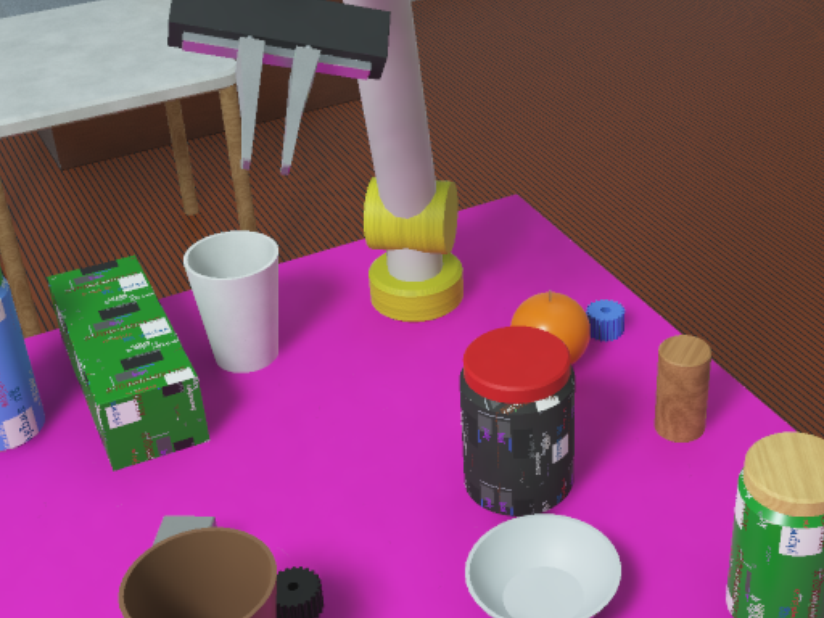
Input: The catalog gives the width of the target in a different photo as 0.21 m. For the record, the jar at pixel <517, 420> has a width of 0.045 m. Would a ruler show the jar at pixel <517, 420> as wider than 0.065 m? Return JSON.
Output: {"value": false}
